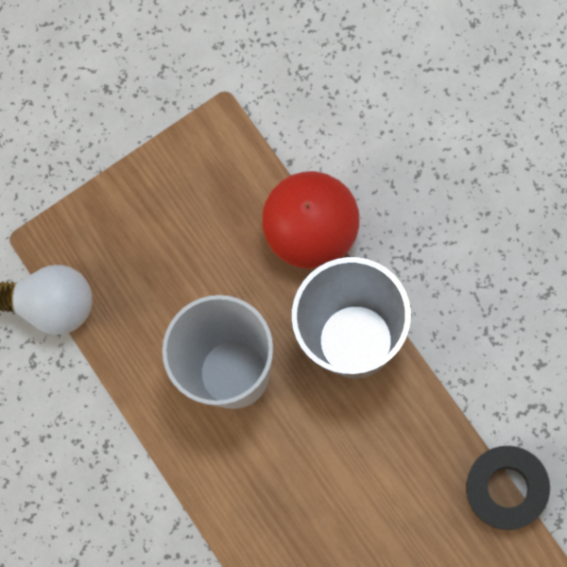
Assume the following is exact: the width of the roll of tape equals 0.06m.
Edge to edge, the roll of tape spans 0.06m.
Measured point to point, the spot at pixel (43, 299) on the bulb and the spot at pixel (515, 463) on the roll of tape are 0.37m apart.
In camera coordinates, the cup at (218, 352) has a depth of 1.11m.
